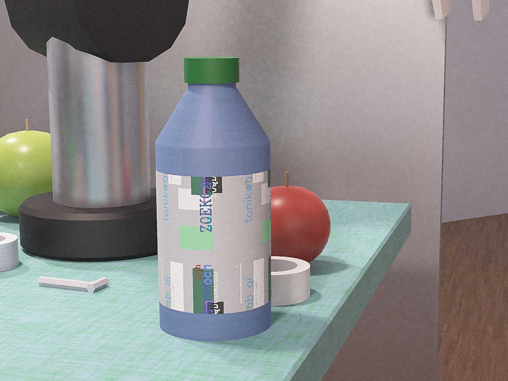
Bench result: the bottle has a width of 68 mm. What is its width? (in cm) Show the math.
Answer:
Actual size ≈ 6.8 cm (as stated)
There's nothing to calculate: the width is 6.8 cm.
